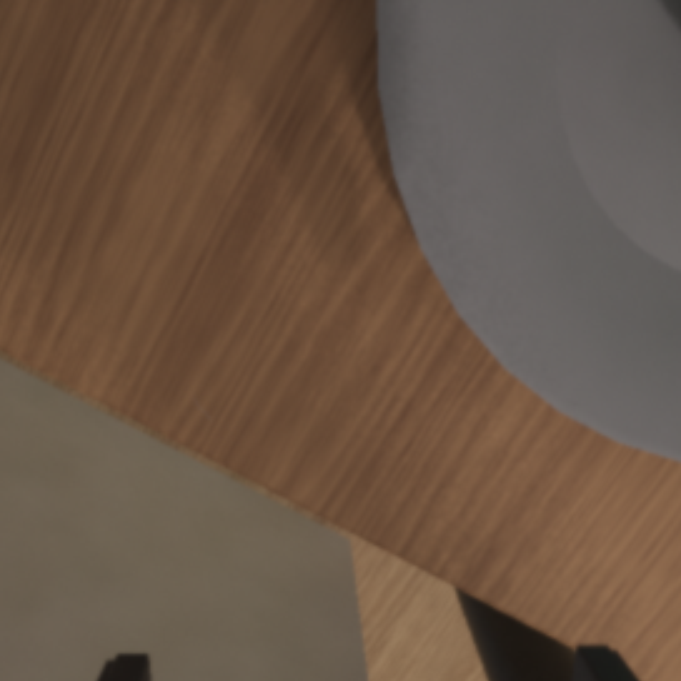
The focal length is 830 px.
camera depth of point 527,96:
8.5 in
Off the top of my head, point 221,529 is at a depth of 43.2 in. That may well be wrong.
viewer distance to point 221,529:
39.8 in
